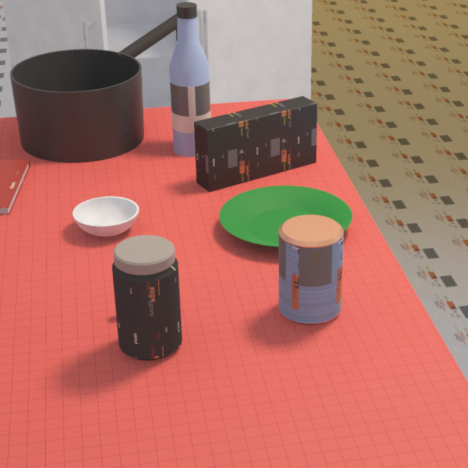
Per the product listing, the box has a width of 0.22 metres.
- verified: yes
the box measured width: 0.22 metres
